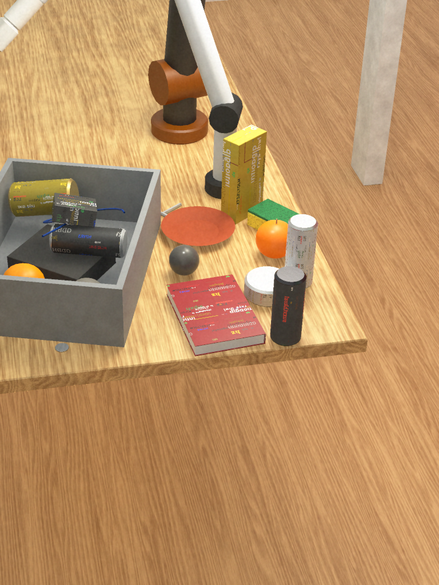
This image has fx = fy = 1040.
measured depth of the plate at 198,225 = 2.1 meters
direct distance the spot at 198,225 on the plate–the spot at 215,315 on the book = 0.3 meters
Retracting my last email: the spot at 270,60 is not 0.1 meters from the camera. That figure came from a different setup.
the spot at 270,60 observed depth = 4.3 meters
